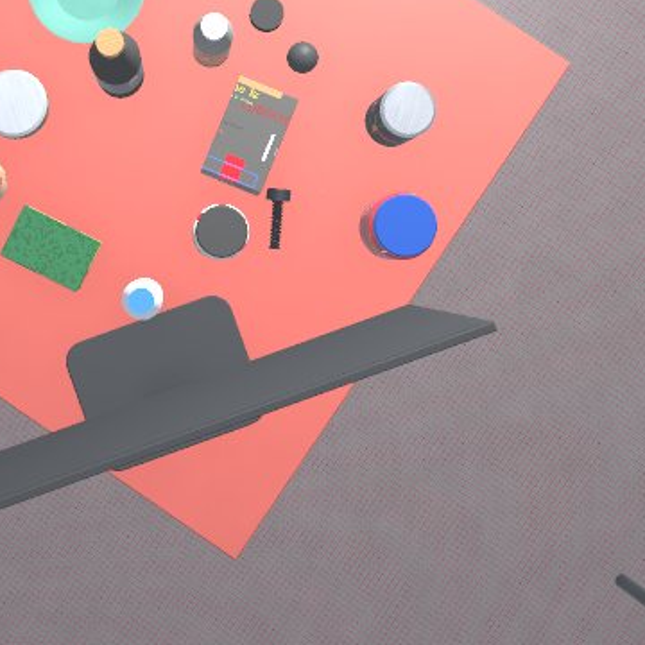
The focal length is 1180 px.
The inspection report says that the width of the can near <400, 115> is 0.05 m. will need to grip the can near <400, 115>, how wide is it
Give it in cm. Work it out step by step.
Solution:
Physical size ≈ 5.0 cm (given)
No estimate is needed, so the answer is 5.0 cm.
